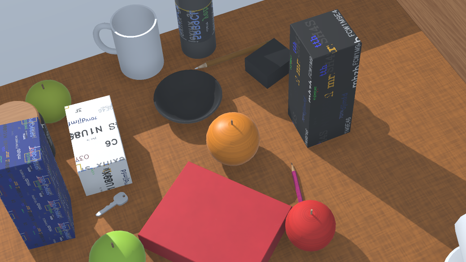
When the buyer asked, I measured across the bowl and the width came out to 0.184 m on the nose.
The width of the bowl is 0.184 m.
